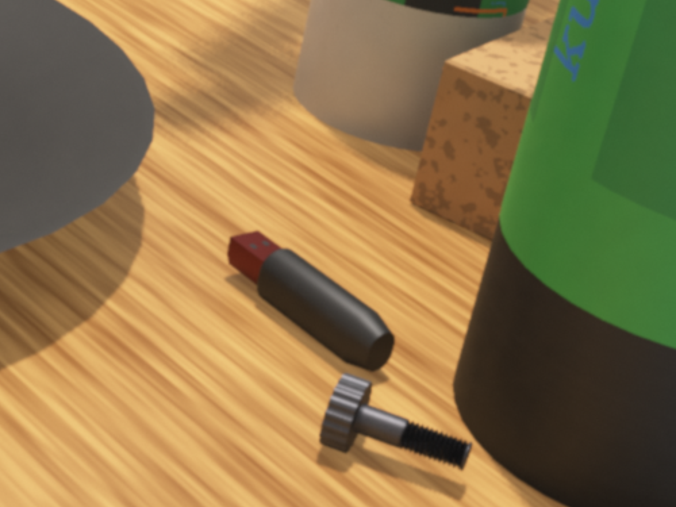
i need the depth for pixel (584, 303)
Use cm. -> 28cm
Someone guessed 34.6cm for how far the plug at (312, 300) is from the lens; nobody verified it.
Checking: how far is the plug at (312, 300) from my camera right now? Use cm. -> 32.4cm
